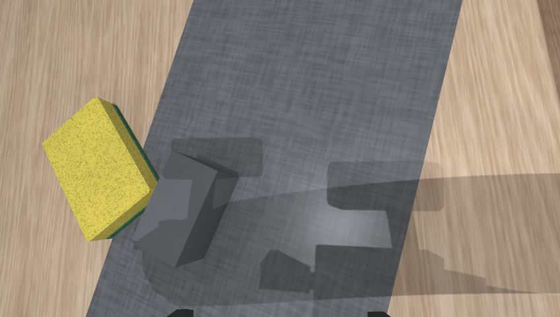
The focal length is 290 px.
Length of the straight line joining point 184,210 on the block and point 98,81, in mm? 198 mm
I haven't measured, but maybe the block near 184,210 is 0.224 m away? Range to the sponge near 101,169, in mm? 257 mm
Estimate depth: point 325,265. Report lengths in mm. 223 mm
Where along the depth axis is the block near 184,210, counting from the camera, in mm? 213 mm
